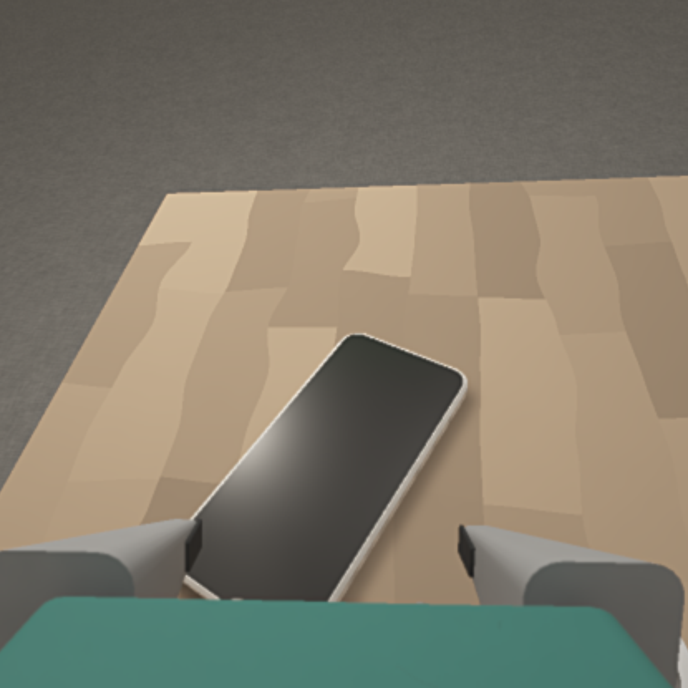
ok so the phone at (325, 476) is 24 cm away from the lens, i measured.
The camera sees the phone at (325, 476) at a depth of 24 cm.
